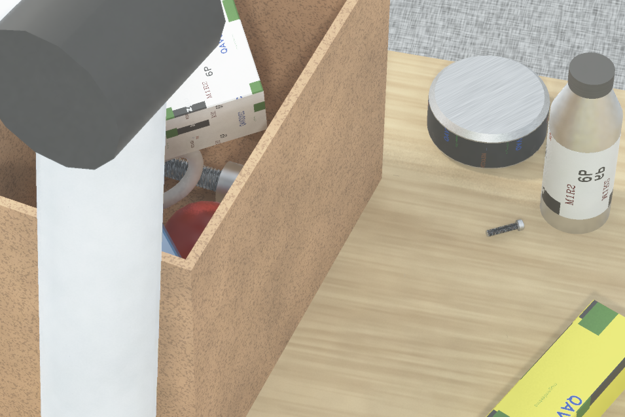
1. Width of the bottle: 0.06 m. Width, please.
0.06 m
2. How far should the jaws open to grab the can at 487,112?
approx. 0.11 m
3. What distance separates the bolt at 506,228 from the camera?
approx. 2.31 m
